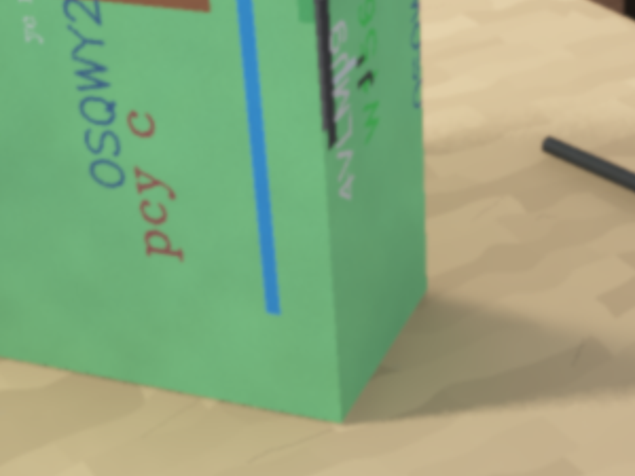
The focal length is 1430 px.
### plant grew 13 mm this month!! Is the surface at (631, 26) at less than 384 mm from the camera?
No.

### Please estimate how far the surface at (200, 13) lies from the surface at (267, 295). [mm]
65 mm.

